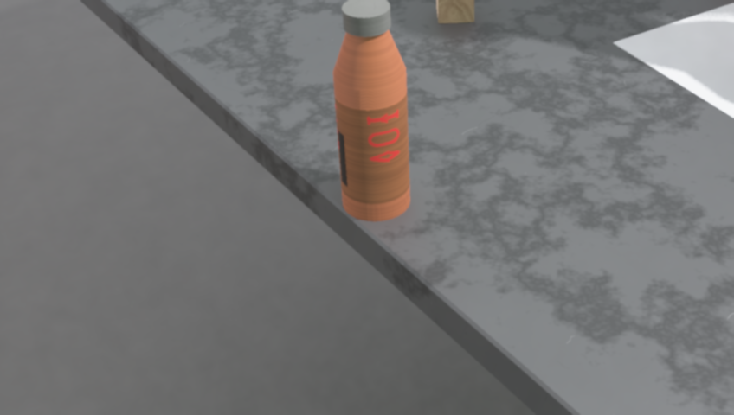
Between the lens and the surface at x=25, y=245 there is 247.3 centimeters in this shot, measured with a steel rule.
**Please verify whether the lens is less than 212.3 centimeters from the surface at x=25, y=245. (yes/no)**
no

